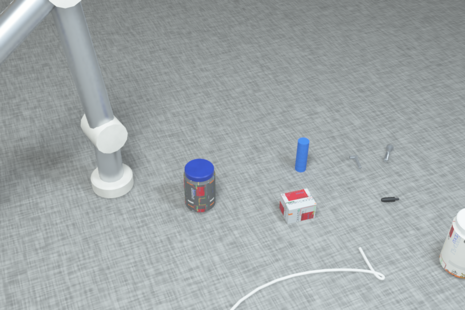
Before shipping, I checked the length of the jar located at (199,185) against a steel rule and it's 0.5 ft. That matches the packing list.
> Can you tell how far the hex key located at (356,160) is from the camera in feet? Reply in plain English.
That's 5.9 ft.
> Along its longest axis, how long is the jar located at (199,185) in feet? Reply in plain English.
It's 0.5 ft.
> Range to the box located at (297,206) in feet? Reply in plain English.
The camera is 5.1 ft from the box located at (297,206).
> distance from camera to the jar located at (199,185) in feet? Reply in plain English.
It's 5.1 ft away.
